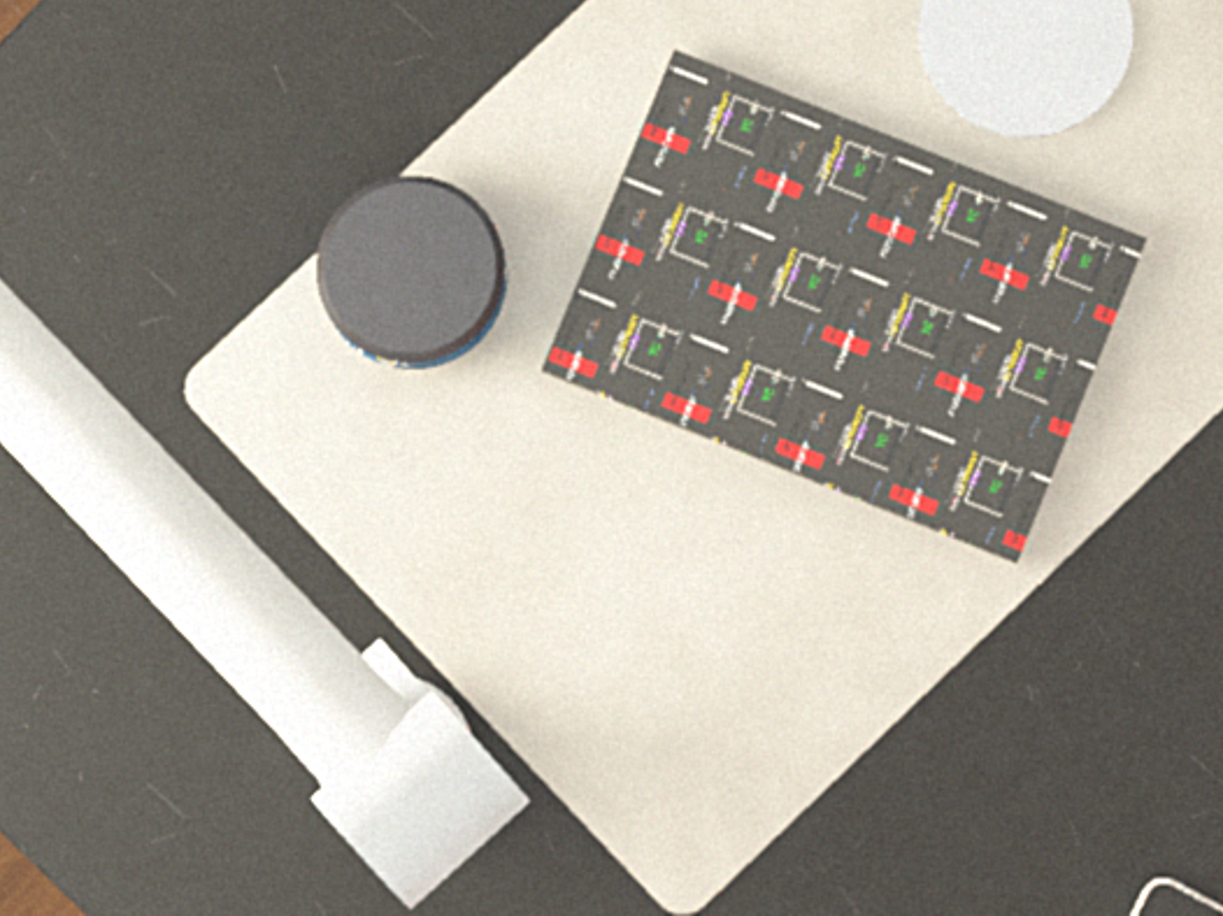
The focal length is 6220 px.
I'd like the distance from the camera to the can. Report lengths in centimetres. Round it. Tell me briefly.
Along the camera's viewing axis, the can is 278 cm out.
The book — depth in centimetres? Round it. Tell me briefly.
The distance from the camera to the book is 281 cm.
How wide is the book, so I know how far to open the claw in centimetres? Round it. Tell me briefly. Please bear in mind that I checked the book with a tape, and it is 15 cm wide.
Edge to edge, the book spans 15 cm.
